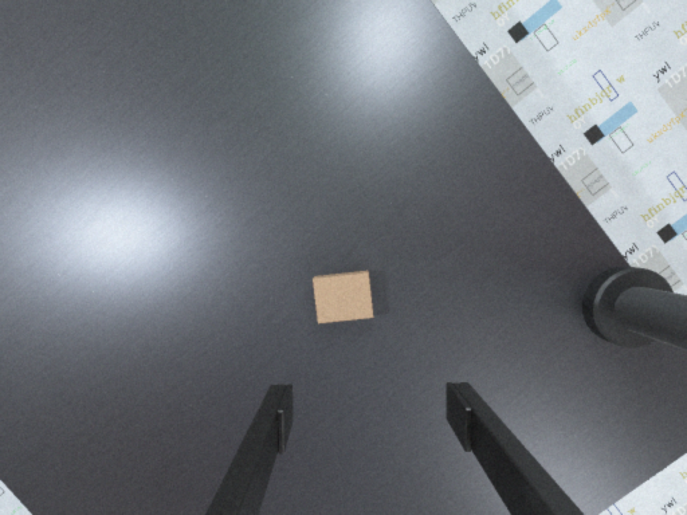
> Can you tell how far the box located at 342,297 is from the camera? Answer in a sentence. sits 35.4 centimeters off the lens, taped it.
No need to estimate: it's 35.4 centimeters.
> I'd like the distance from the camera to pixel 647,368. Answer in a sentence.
The depth is 37.8 centimeters.
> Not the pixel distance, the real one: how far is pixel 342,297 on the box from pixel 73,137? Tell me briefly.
35.6 centimeters
